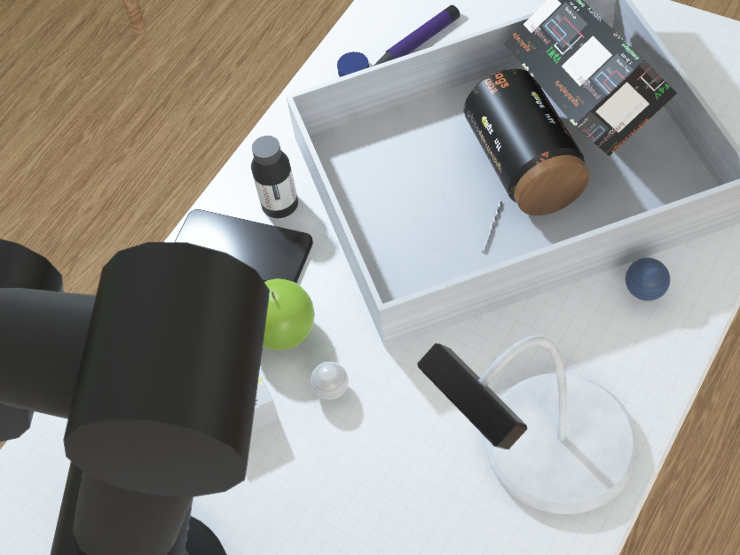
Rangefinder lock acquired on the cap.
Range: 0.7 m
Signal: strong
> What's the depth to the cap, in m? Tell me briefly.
Depth: 0.7 m.
